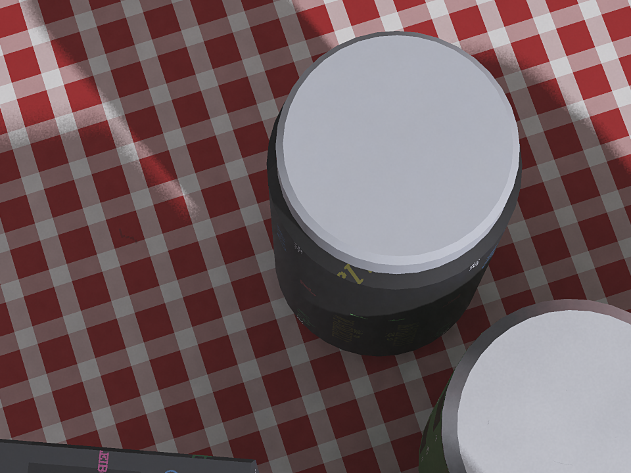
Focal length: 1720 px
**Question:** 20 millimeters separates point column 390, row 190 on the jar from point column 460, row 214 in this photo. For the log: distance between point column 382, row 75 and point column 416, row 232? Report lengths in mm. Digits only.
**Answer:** 45

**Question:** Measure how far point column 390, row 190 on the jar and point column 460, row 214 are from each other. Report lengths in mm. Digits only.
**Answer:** 20

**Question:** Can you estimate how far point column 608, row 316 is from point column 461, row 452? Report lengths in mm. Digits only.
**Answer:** 57

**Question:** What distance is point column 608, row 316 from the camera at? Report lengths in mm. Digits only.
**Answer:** 486

